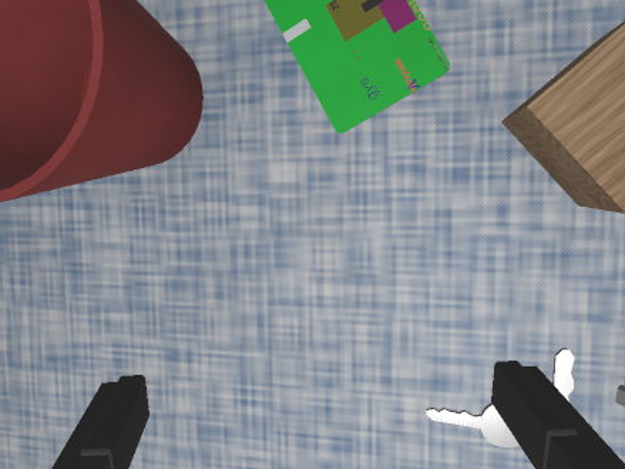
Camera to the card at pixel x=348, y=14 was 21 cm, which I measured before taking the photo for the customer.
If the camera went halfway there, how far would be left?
10.5 cm.
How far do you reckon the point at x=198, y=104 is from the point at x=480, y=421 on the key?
18.2 cm.
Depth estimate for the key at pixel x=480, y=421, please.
21.7 cm.
